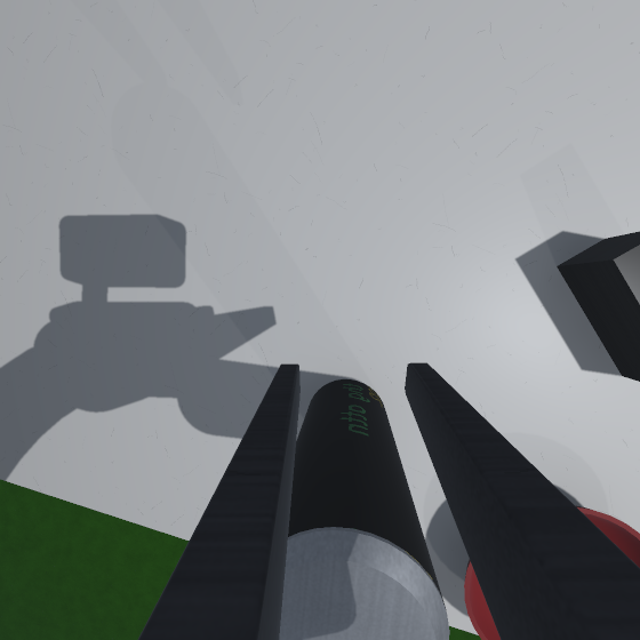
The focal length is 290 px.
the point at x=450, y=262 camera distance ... 0.187 m.
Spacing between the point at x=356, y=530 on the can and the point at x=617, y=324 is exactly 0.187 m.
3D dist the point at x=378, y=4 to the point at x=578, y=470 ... 0.318 m.
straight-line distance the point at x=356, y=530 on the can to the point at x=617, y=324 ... 0.187 m.
